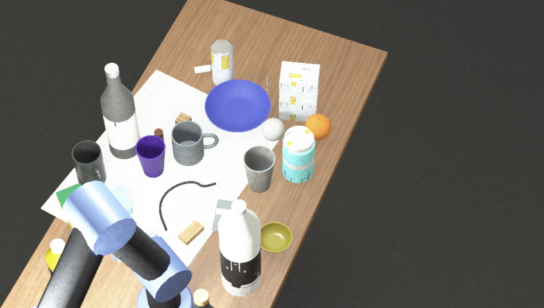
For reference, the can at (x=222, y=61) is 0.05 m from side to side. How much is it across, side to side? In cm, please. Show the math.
Actual size ~ 5.0 cm (from the question)
There's nothing to calculate: the width is 5.0 cm.
